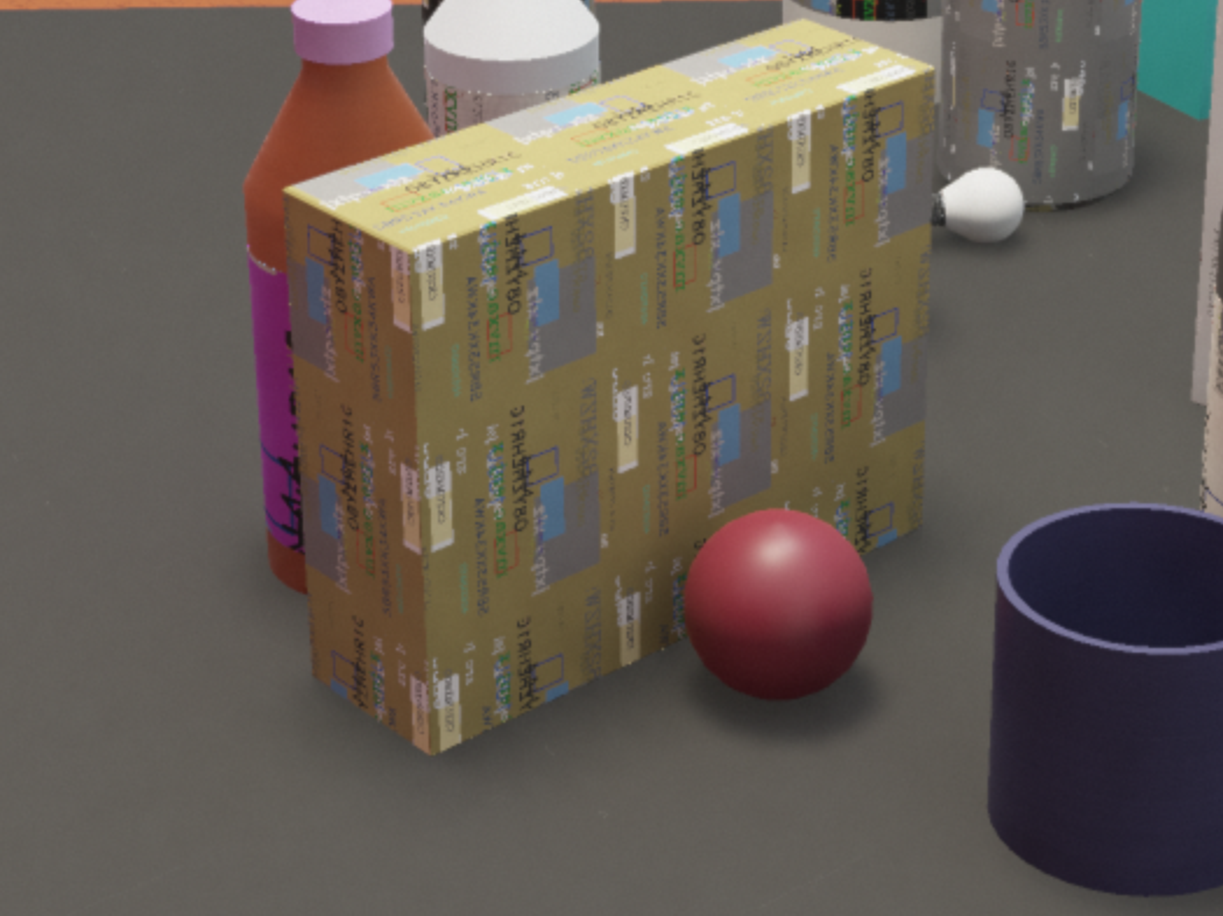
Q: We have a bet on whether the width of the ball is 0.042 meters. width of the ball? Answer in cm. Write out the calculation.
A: Distance from the camera ≈ 96.5 cm
Edges: (710, 538), (845, 673)
Size in the image = sqrt((845 - 710)^2 + (673 - 538)^2) = 191 px
Focal length ≈ 3270 px
Real size = distance from the camera * size in the image / focal length = 96.5 * 191 / 3270 = 5.6 cm
